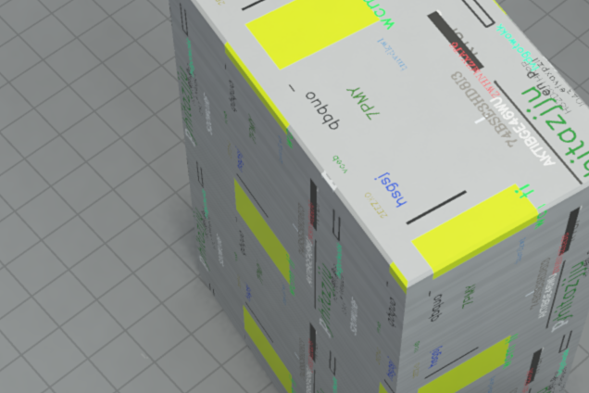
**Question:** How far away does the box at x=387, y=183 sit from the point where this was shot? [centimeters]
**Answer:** About 34.6 cm

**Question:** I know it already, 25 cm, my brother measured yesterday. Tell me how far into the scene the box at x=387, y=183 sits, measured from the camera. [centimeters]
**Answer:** 25 cm

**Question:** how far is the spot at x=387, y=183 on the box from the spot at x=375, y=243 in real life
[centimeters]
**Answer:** About 1.1 cm

